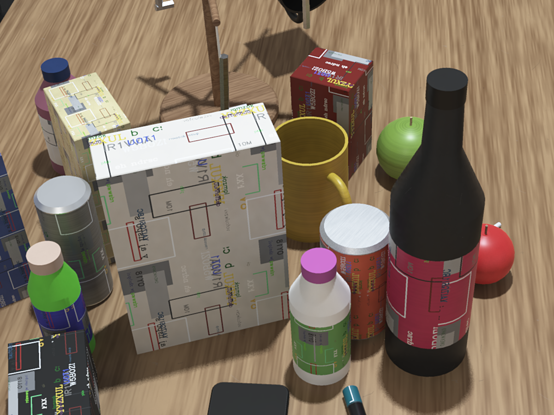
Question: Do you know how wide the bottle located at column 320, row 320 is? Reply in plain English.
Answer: 5.2cm or so.

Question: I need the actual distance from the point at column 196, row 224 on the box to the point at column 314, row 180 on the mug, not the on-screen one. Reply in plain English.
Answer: Straight line: 17.3cm.

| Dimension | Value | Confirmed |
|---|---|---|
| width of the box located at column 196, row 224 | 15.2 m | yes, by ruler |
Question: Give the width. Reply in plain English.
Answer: About 15.2cm, going by the photo. Is 15.2 m a typo?

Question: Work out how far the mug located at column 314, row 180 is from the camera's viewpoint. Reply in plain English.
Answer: It's roughly 95.1cm from the lens.

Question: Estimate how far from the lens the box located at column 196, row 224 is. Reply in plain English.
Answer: Approximately 82.1cm.

